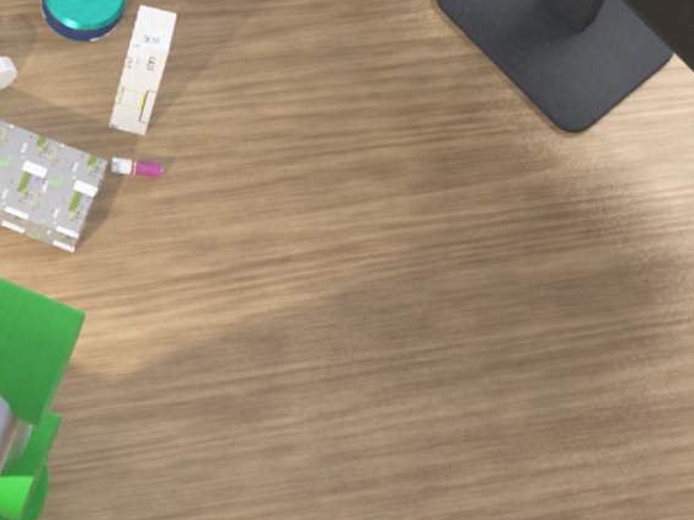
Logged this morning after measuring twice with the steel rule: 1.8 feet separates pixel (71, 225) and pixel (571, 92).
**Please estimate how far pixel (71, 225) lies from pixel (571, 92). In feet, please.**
I'll go with the given 1.8 feet.

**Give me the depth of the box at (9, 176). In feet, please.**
Depth: 12.7 feet.

